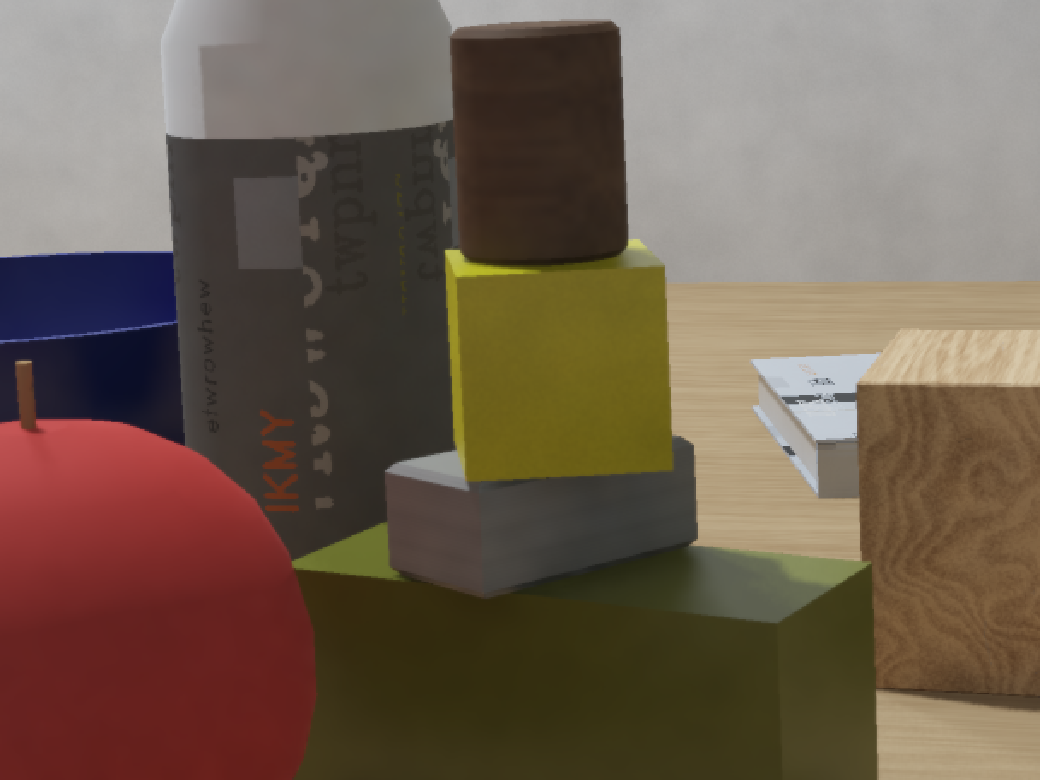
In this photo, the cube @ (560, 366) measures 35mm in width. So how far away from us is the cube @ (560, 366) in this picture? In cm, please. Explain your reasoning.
Physical span: about 3.5 cm (as stated)
Edges: (450, 366), (667, 354)
Apparent span = sqrt((667 - 450)^2 + (366 - 354)^2) = 217 px
Focal length: about 2560 px
Distance = focal length * physical span / apparent span = 2560 * 3.5 / 217 = 41.3 cm
